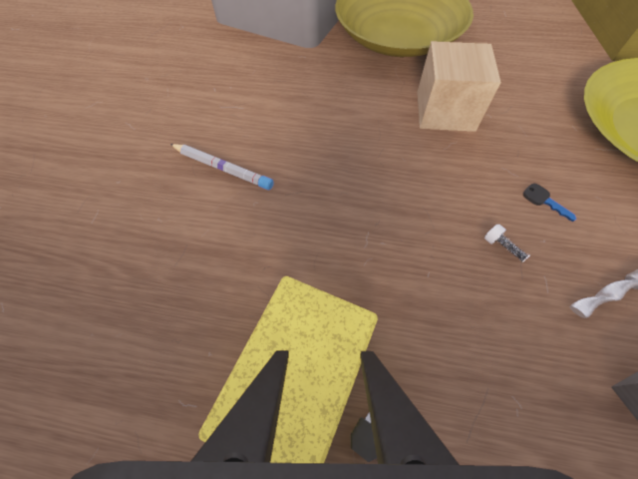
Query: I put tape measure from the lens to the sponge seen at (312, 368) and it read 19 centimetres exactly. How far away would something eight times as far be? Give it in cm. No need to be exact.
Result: 152 centimetres.
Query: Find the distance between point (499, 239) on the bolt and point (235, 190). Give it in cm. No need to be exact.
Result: 22 centimetres.
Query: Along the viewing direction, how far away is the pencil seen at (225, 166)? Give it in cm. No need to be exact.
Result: 30 centimetres.
